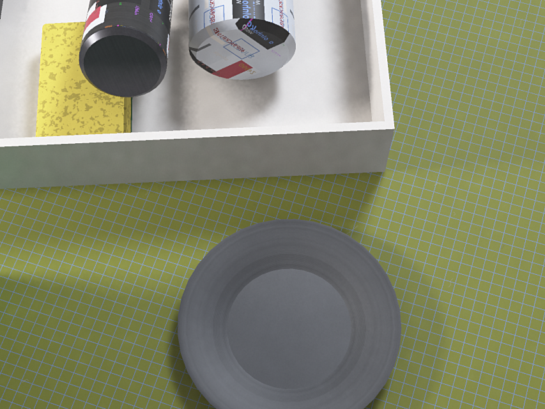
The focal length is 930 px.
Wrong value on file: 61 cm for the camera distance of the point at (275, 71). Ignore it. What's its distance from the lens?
It's roughly 80.3 cm from the lens.

